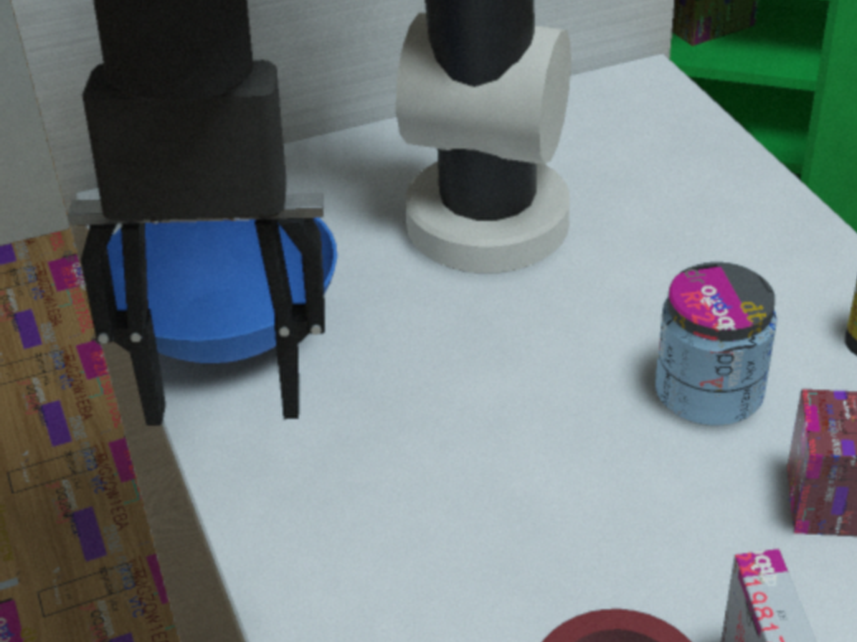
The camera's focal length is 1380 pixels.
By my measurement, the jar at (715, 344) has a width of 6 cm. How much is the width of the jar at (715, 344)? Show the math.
Physical size ≈ 6.0 cm (as stated)
There's nothing to calculate: the width is 6.0 cm.
